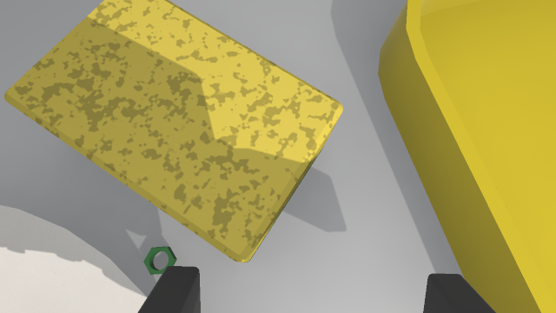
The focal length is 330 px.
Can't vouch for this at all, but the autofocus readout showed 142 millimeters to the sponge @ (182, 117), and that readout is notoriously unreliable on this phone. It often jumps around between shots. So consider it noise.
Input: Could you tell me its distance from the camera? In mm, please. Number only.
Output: 103
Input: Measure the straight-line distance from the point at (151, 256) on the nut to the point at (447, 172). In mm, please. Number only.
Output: 115
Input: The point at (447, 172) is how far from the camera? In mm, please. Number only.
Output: 123
